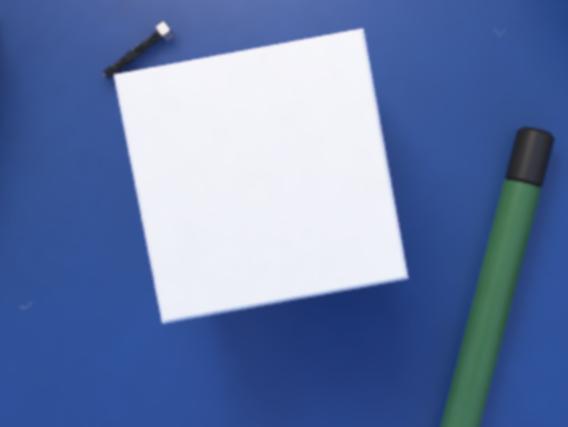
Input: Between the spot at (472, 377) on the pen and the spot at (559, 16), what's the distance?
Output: My estimate is 100 mm.
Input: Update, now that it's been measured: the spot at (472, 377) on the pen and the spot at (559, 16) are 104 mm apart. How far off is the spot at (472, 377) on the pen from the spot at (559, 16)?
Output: It comes to 104 mm.
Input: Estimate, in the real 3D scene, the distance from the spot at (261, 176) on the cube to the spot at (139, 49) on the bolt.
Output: Straight line: 75 mm.
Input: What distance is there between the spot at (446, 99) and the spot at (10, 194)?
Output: 127 mm
